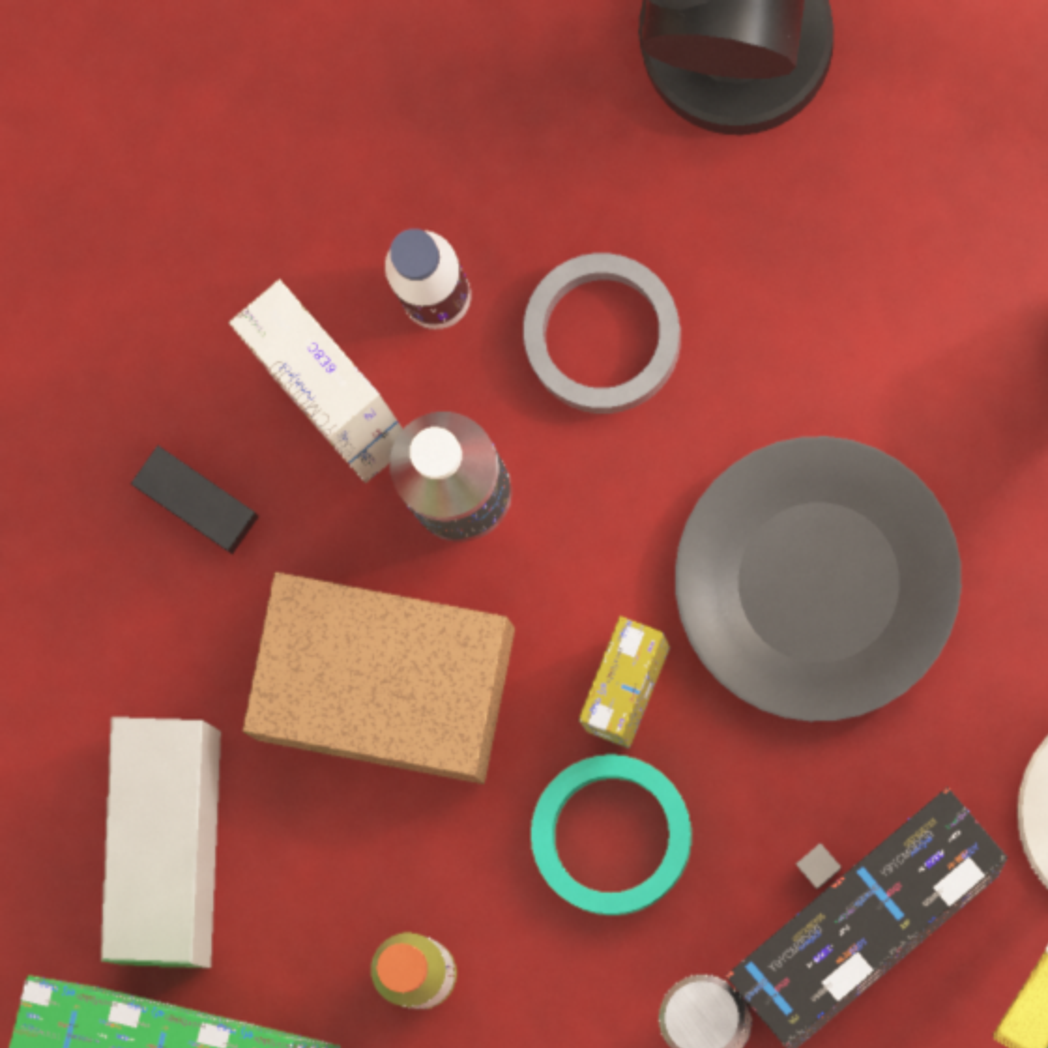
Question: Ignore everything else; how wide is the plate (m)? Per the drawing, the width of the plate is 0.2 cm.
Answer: I think there's been a mix-up: it looks like 0.2m, not 0.2 cm.

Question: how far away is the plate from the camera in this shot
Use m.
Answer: 2.7m

